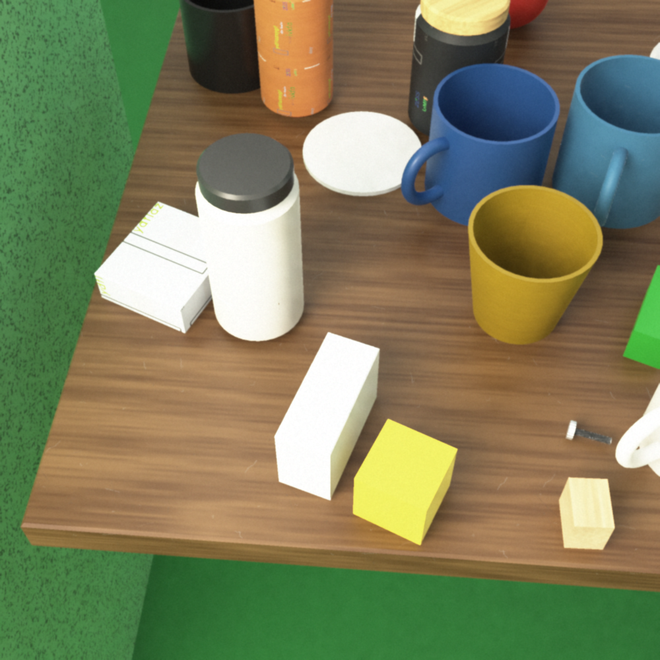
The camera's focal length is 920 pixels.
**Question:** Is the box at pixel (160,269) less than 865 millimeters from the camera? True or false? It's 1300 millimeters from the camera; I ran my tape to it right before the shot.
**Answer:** False.

